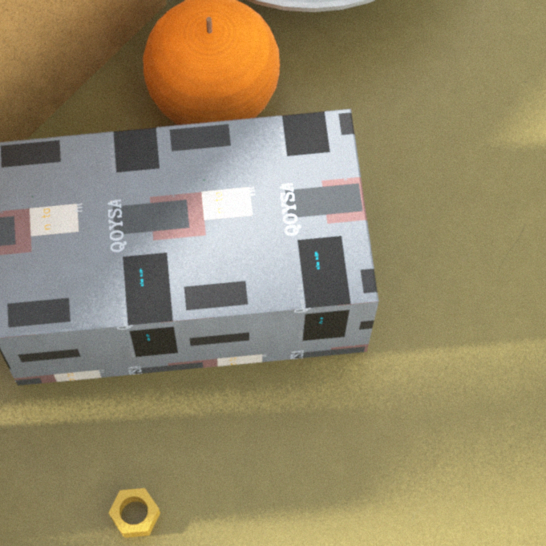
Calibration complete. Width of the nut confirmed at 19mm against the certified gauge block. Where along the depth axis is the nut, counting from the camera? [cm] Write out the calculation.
Physical size ≈ 1.9 cm (your figure)
Edge pixels: (116, 524), (152, 500)
Apparent size = √((152 - 116)² + (524 - 500)²) = 43 px
Focal length ≈ 1390 px
Depth = focal length · physical size / apparent size = 1390 · 1.9 / 43 = 61.4 cm
